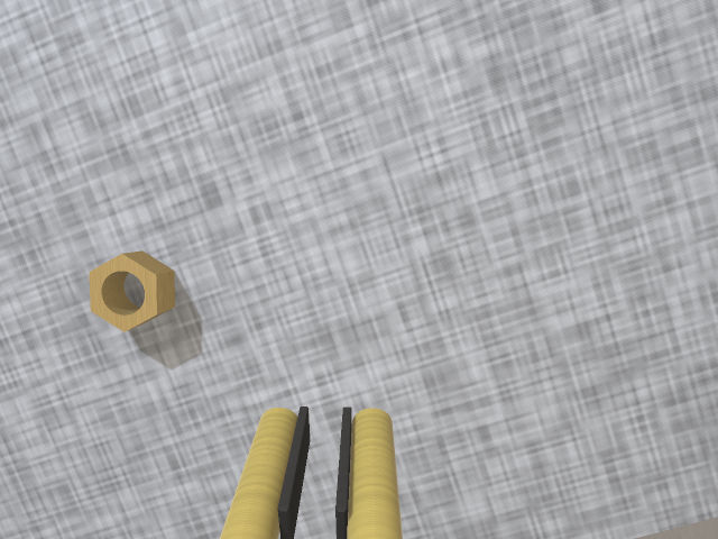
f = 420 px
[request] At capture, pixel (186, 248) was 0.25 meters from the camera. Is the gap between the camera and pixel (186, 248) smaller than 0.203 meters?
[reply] No
